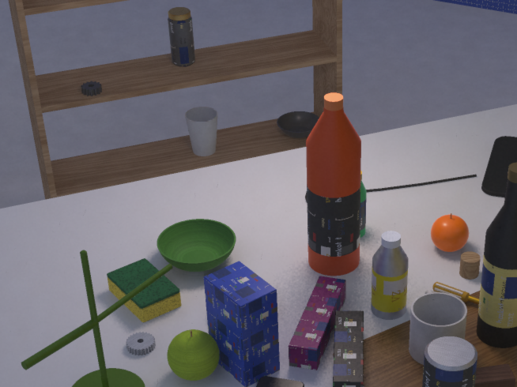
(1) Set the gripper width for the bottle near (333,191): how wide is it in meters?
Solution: That'd be about 0.09 meters.
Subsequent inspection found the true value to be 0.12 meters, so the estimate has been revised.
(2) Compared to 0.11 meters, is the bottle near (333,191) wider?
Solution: yes
